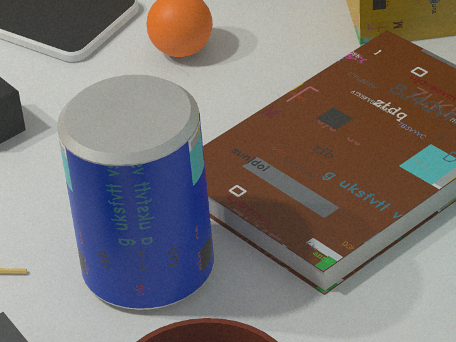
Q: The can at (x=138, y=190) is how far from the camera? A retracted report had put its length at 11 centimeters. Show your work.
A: Actual size: about 12.6 cm
Endpoints: (120, 76), (159, 307)
Size in pixels = sqrt((159 - 120)^2 + (307 - 76)^2) = 234 px
Focal length: about 1600 px
Distance from the camera = focal length * actual size / size in pixels = 1600 * 12.6 / 234 = 86.2 cm
